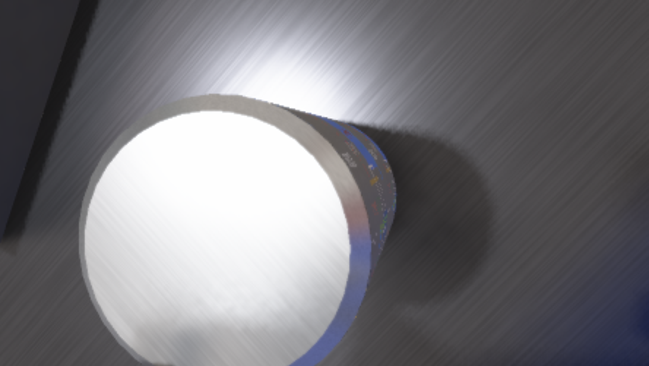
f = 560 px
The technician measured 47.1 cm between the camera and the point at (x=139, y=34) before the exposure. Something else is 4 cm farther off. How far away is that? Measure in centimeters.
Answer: 51.1
